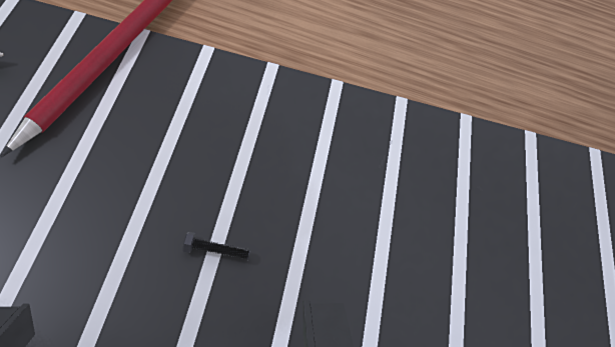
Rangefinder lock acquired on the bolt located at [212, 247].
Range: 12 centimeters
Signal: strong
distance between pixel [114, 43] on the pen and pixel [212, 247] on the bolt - 7.3 centimeters
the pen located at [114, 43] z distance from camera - 14 centimeters
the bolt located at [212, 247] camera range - 12 centimeters
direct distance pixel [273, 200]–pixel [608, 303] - 10 centimeters
